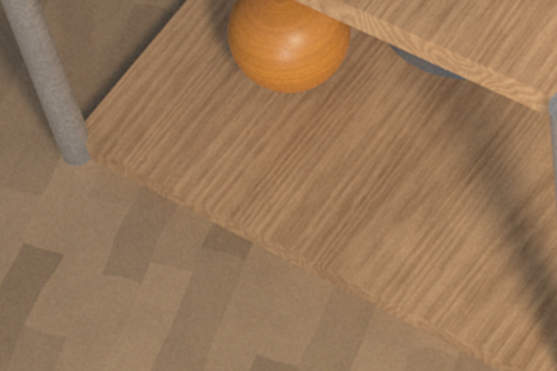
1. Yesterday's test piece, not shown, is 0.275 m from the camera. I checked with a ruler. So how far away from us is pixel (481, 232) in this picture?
Depth: 1.093 m.
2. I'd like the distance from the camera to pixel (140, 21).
Roughly 1.216 m.
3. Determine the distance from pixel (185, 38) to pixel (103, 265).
Looks like 0.137 m.
